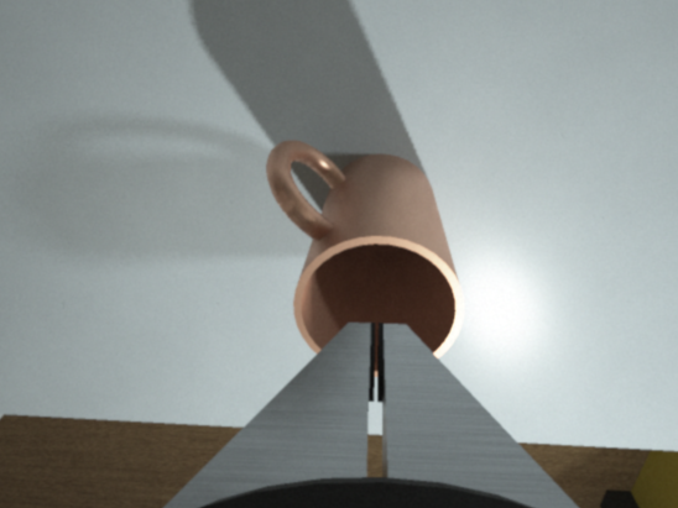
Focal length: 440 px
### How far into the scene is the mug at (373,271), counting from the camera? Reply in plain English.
Somewhere near 25.4 cm.

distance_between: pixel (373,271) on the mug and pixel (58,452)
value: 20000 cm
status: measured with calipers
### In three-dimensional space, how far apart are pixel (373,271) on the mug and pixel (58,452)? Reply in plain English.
It looks closer to 188.2 cm, so I'd double-check that 20000 cm.

